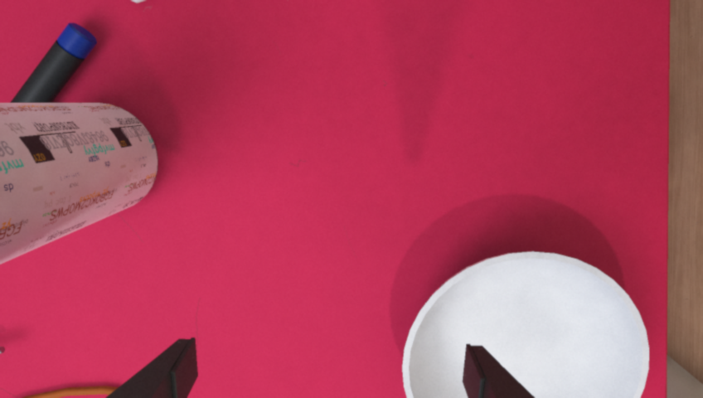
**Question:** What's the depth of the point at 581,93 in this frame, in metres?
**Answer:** 0.22

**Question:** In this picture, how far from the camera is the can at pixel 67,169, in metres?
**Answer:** 0.159

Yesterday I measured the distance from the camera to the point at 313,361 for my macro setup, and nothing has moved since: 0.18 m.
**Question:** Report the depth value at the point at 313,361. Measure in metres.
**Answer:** 0.18

